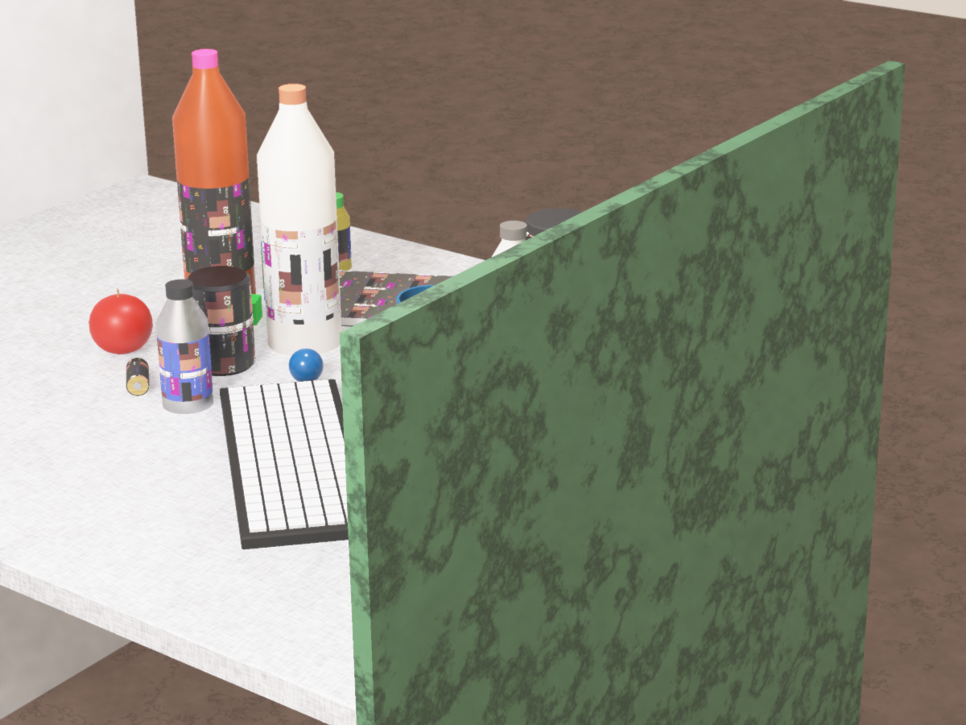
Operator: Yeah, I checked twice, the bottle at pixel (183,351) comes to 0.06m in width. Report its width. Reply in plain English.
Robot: You said it's 0.06m.
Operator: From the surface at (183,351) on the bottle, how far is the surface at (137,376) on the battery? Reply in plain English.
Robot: I get 0.1m.
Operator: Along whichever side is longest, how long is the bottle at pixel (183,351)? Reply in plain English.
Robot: 0.16m end to end.
